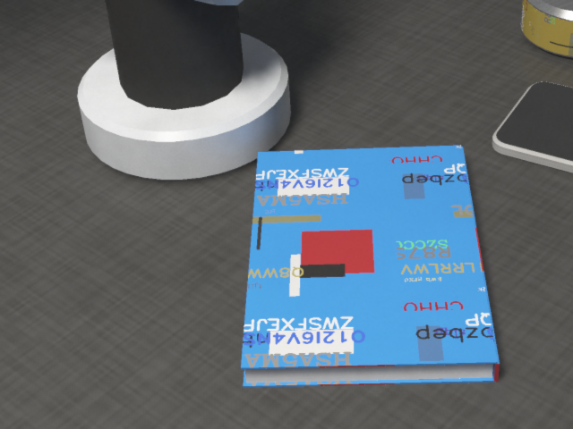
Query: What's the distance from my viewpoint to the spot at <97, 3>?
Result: About 0.841 meters.
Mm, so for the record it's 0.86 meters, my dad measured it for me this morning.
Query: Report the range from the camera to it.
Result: The answer is 0.86 meters.
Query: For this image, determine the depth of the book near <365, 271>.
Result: The camera is 0.578 meters from the book near <365, 271>.
